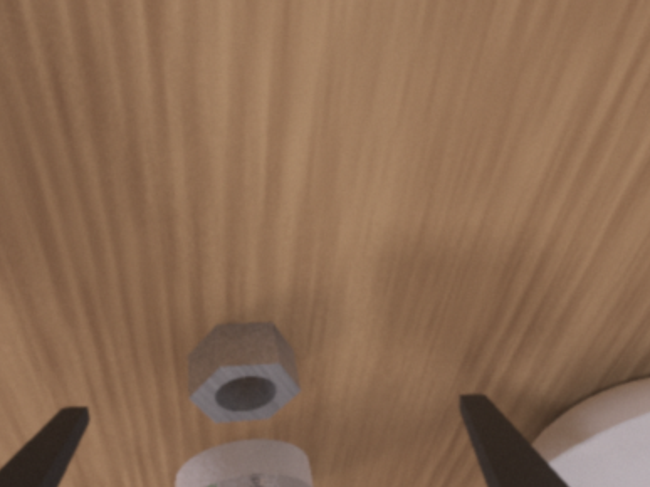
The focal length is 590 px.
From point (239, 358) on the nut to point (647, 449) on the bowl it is 247mm.
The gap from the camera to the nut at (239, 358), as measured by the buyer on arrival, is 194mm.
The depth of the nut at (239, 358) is 194mm.
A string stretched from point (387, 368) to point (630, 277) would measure 99mm.
